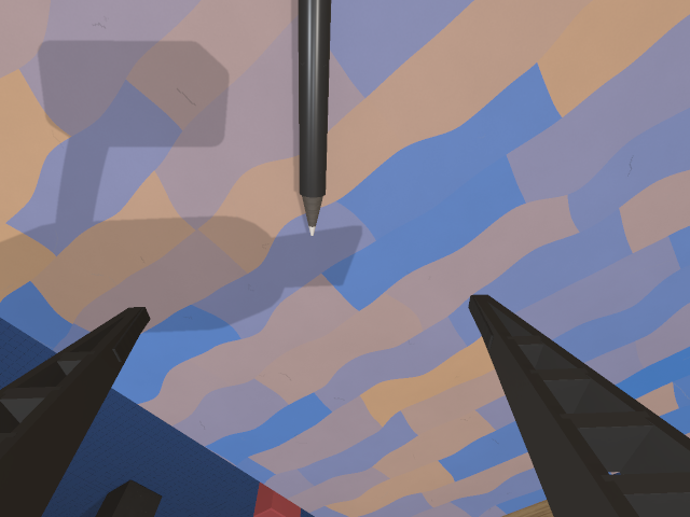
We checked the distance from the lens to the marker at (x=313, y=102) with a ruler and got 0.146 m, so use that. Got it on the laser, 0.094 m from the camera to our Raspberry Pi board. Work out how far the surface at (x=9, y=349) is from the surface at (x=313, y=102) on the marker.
1.794 m.
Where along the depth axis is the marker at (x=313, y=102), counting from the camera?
0.146 m.
